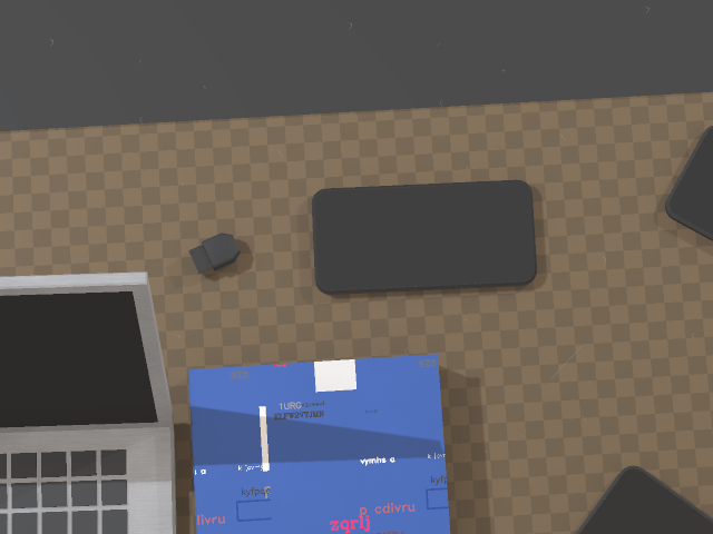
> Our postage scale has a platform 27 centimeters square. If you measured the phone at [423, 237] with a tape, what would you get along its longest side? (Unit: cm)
14 centimeters
